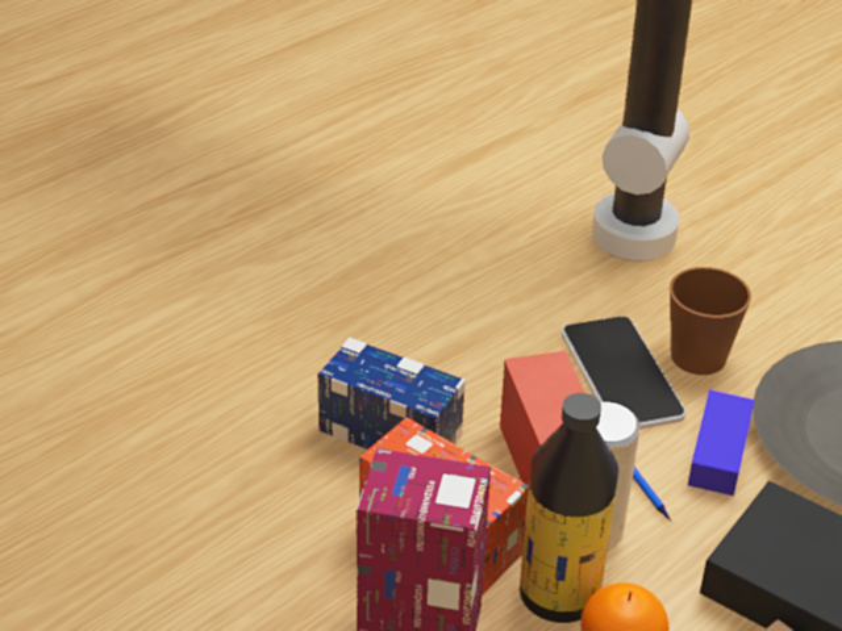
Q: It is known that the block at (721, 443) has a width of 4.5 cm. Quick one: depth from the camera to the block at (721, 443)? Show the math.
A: True span = 4.5 cm, as given
Opposite edges: (698, 437), (744, 448)
Apparent span = sqrt((744 - 698)^2 + (448 - 437)^2) = 47 px
Focal length ≈ 1540 px
Distance = focal length * true span / apparent span = 1540 * 4.5 / 47 = 147.4 cm
